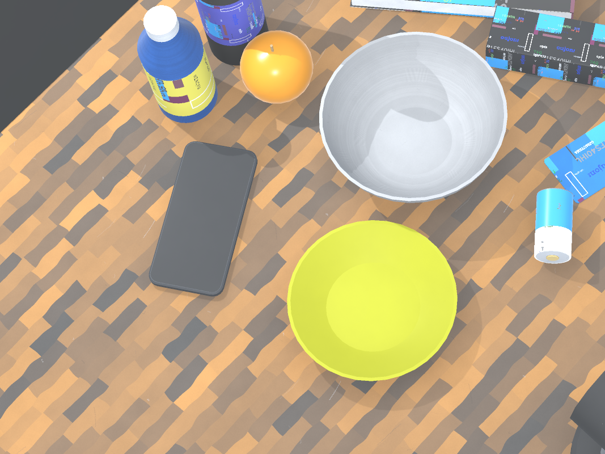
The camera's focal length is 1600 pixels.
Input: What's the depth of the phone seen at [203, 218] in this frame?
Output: 1.49 meters.
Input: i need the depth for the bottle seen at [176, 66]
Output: 1.44 meters.
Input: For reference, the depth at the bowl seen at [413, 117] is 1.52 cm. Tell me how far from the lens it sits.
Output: It looks closer to 1.52 meters, so I'd double-check that 1.52 cm.
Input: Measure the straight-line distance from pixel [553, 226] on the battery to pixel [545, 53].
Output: 0.17 meters.
